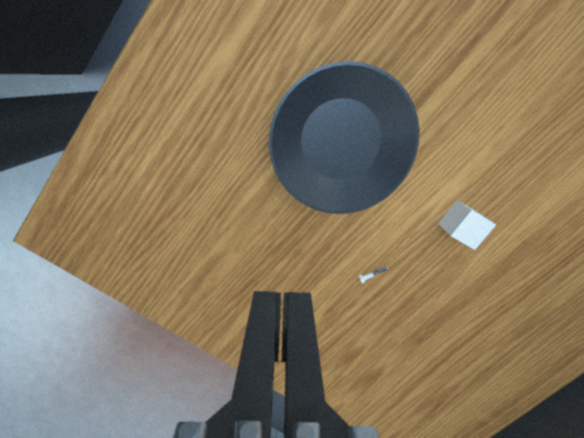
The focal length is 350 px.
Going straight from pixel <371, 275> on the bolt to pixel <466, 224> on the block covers 12 cm.
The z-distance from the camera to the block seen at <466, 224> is 36 cm.
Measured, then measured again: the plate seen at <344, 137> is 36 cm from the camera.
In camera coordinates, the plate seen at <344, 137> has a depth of 36 cm.
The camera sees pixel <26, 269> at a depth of 118 cm.
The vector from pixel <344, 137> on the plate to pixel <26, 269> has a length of 128 cm.
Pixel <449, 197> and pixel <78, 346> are 143 cm apart.
